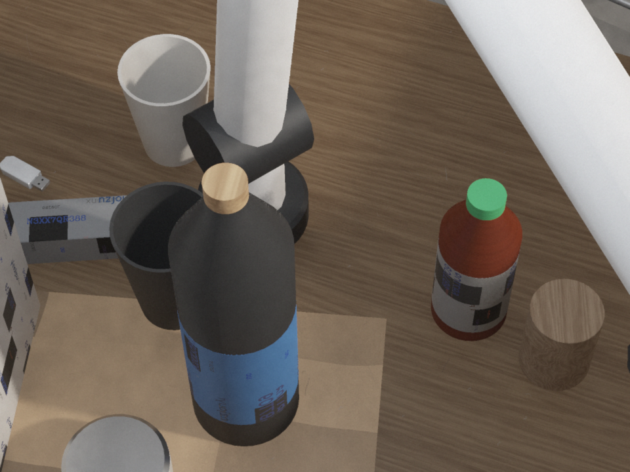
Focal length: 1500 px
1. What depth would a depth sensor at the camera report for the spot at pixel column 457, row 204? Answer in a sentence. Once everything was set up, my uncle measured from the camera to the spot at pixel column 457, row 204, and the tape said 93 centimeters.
Relative to the camera, the spot at pixel column 457, row 204 sits at a depth of 93 centimeters.
